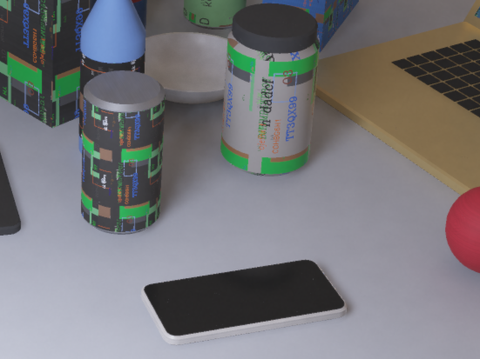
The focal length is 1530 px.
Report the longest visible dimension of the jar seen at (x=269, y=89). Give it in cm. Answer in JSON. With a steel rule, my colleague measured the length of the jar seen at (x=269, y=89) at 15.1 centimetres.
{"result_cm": 15.1}
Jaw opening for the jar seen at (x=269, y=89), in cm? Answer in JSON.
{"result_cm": 7.7}
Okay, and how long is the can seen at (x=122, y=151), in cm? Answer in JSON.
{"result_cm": 13.4}
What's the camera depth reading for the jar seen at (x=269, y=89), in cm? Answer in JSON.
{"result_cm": 130}
